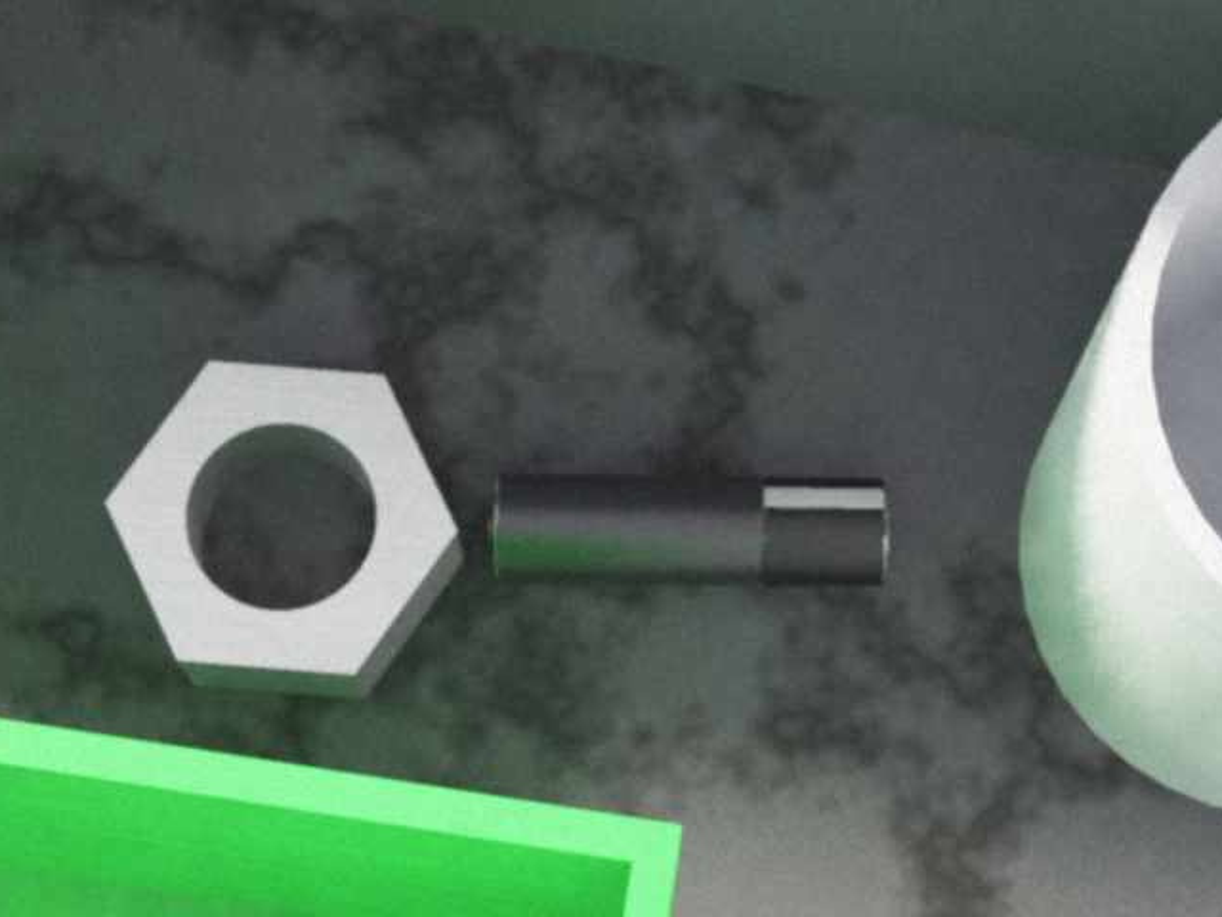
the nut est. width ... 3.8 centimetres
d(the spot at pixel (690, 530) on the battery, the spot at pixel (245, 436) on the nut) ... 5.8 centimetres
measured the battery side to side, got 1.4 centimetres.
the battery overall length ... 5.1 centimetres
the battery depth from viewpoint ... 50.9 centimetres
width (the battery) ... 1.4 centimetres
